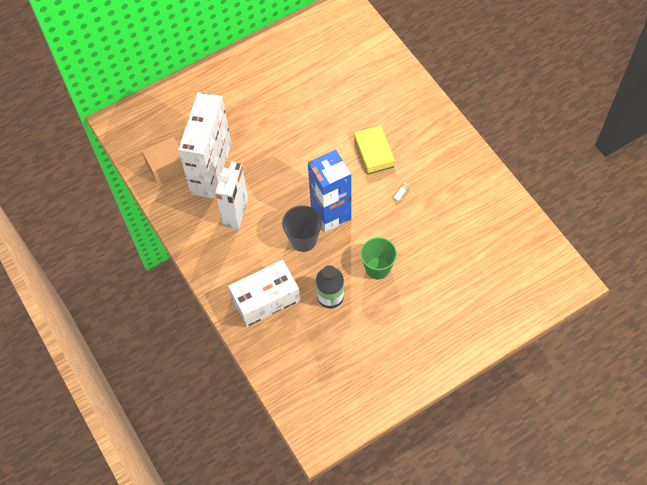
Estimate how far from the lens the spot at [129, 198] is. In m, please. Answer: 2.83 m
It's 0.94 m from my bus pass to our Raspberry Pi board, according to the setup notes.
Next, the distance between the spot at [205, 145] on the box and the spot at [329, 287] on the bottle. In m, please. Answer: 0.41 m
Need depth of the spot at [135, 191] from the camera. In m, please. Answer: 2.34 m
